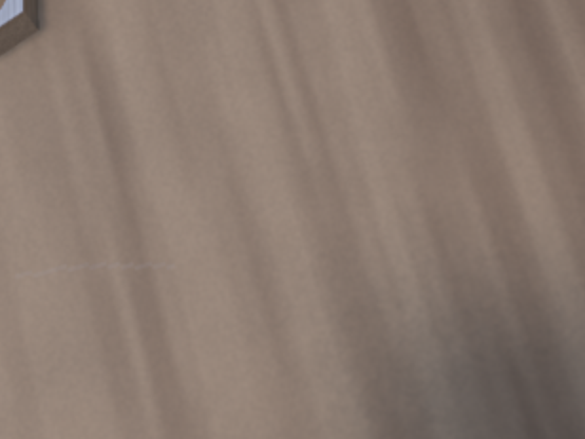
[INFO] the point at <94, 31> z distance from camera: 14 cm
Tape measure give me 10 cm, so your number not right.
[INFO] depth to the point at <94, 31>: 10 cm
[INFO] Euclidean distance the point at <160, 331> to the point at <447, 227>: 3 cm
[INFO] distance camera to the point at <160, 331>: 9 cm
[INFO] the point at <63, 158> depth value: 10 cm
